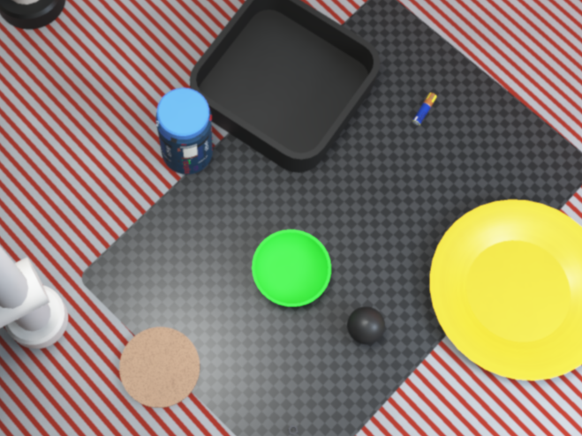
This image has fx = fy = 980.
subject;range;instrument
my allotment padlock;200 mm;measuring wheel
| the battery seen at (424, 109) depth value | 1207 mm |
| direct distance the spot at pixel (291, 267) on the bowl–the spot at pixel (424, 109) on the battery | 260 mm |
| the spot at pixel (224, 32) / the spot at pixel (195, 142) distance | 178 mm |
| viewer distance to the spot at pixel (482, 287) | 1152 mm |
